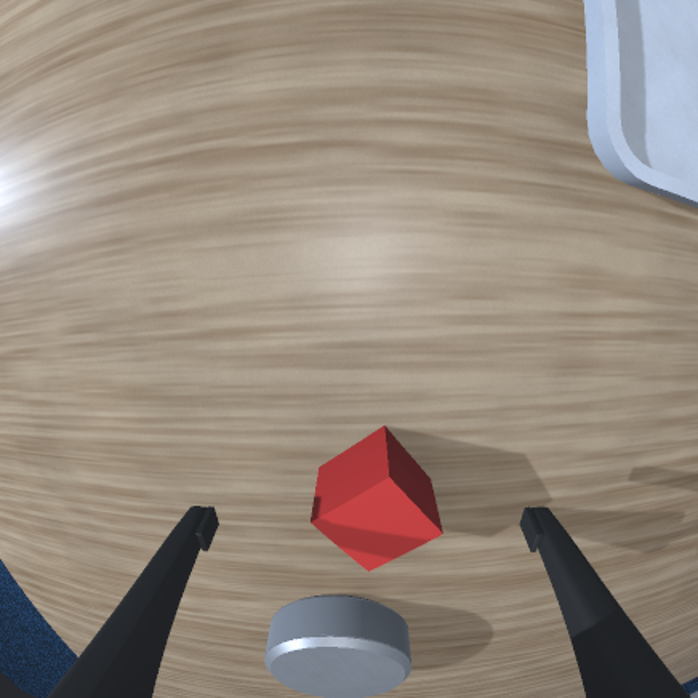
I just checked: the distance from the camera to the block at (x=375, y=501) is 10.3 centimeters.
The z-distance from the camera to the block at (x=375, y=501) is 10.3 centimeters.
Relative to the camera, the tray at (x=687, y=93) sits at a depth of 8.1 centimeters.
